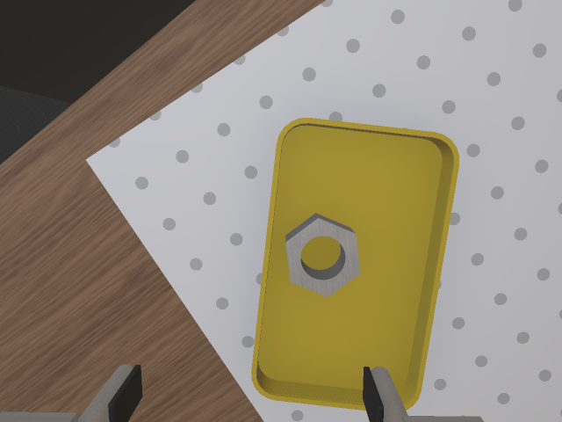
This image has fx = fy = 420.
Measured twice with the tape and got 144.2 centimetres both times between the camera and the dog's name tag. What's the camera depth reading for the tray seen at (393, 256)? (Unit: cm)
24.8

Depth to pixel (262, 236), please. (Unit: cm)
25

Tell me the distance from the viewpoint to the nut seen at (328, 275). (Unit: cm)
23.5

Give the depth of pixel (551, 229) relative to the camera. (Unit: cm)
24.8

